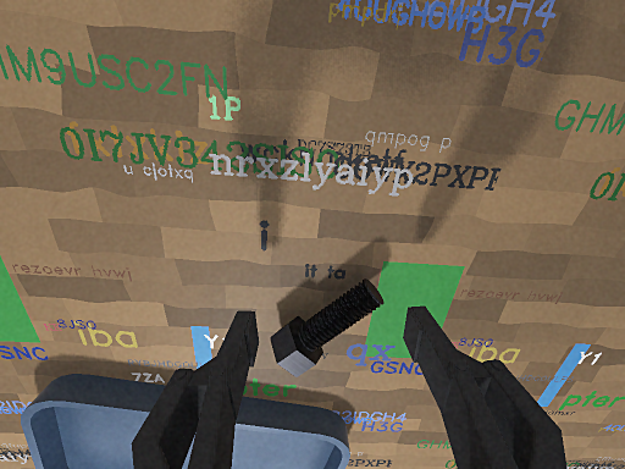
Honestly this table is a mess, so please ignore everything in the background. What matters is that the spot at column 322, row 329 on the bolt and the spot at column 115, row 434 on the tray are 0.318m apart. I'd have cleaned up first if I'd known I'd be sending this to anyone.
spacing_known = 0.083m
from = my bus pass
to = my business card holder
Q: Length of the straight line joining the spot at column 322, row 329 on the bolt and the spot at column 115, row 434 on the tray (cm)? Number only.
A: 31.8
